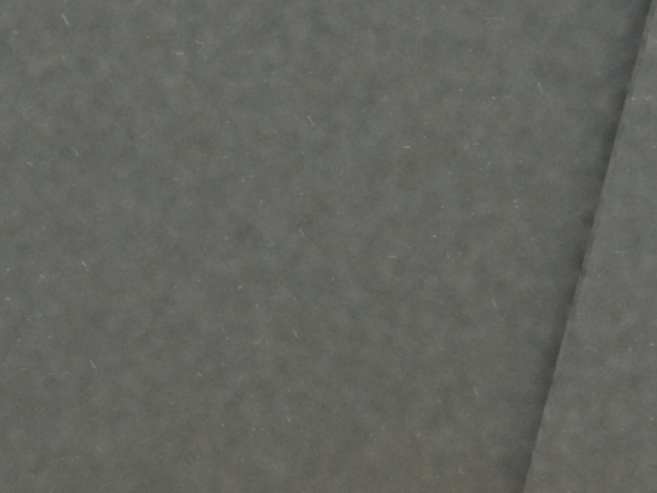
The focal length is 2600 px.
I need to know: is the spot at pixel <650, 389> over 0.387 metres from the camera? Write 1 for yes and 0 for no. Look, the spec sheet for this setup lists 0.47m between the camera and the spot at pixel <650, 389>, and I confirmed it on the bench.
1

